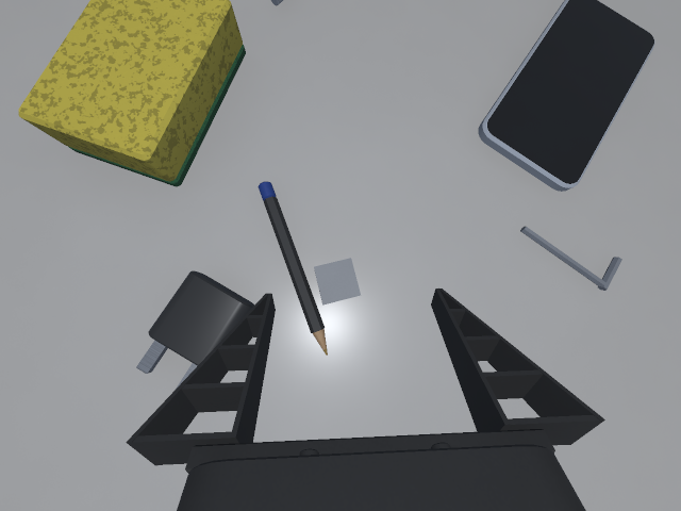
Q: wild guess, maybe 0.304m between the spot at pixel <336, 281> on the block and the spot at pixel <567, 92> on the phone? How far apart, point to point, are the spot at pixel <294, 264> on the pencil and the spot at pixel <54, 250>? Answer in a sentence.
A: The 3D distance between the spot at pixel <294, 264> on the pencil and the spot at pixel <54, 250> comes to 0.131m.
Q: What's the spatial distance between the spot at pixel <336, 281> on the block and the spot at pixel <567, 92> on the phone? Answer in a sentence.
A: Measured in 3D, the distance from the spot at pixel <336, 281> on the block to the spot at pixel <567, 92> on the phone is 0.201m.
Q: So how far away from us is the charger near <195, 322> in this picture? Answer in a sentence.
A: The range from the camera to the charger near <195, 322> is 0.132m.
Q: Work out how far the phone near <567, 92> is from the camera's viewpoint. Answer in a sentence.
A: Seen from the camera, the phone near <567, 92> lies at a depth of 0.181m.
